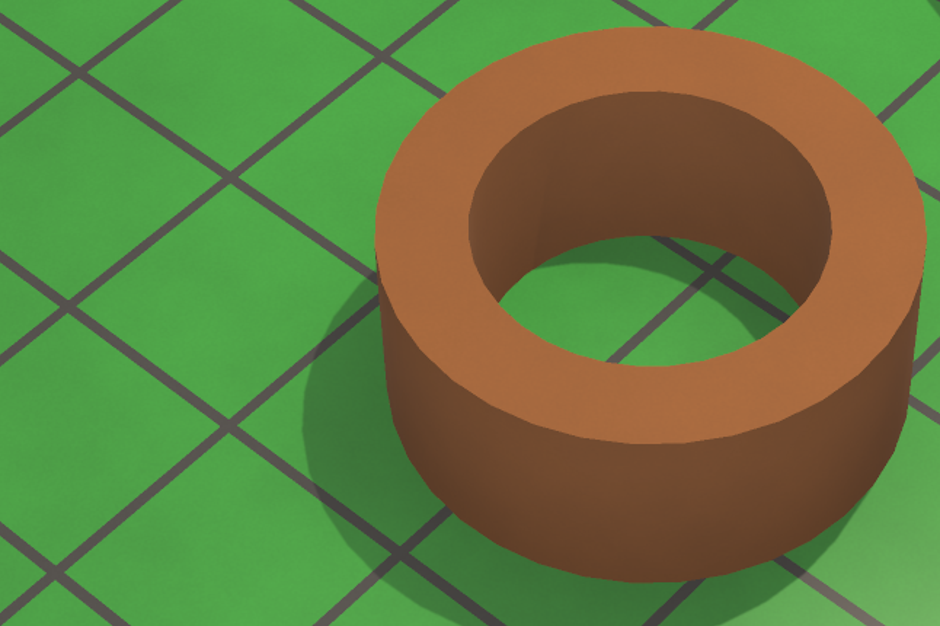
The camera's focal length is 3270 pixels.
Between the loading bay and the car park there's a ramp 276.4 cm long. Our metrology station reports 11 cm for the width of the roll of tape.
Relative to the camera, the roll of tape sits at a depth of 64.4 cm.
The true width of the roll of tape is 11 cm.
